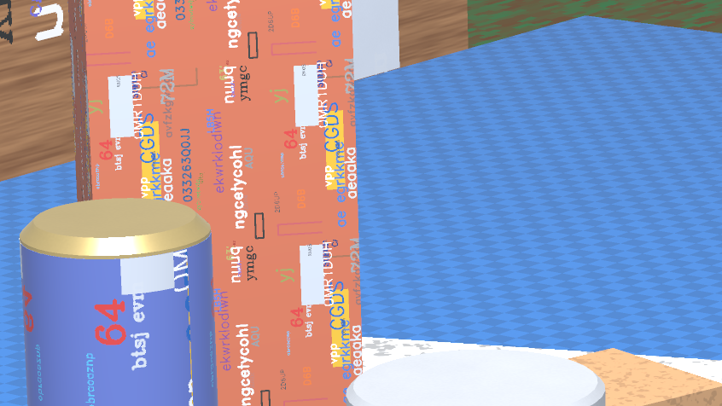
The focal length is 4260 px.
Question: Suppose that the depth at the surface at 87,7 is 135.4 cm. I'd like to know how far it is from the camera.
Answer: 135.4 cm.

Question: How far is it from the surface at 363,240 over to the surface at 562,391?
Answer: Approximately 60.9 cm.

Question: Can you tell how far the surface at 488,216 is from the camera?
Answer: Approximately 186.6 cm.

